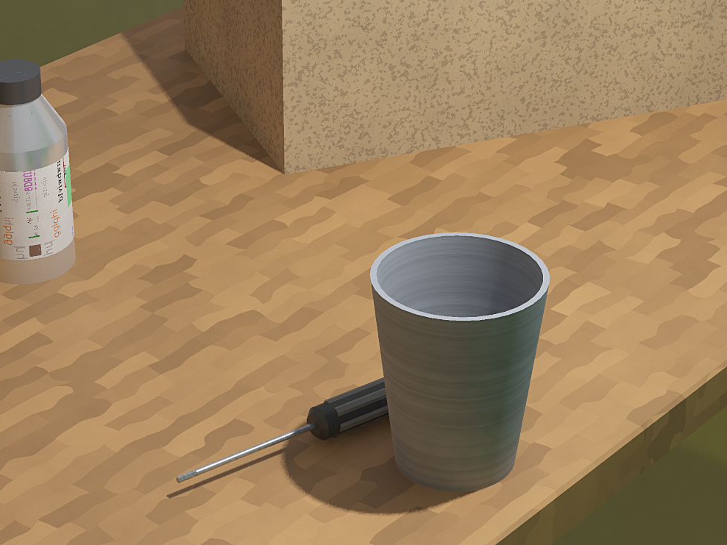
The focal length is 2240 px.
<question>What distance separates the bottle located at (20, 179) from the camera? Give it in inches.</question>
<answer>46.9 inches</answer>
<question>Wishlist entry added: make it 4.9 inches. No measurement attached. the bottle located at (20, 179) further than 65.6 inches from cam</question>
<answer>nope</answer>
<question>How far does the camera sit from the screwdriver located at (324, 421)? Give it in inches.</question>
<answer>42.5 inches</answer>
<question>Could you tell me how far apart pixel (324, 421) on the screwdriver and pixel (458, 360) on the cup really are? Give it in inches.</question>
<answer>4 inches</answer>
